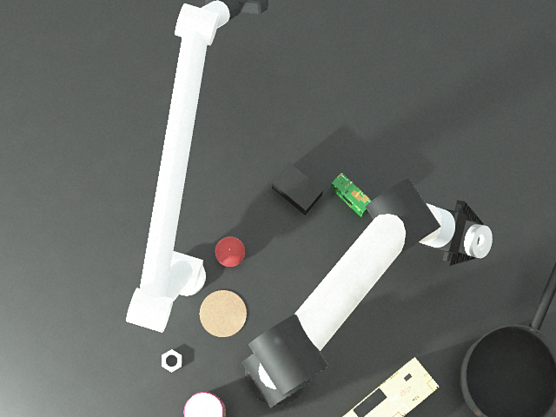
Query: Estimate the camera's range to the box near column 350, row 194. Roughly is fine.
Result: approximately 10 ft
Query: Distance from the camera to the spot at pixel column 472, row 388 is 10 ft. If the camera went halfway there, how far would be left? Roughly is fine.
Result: 5 ft
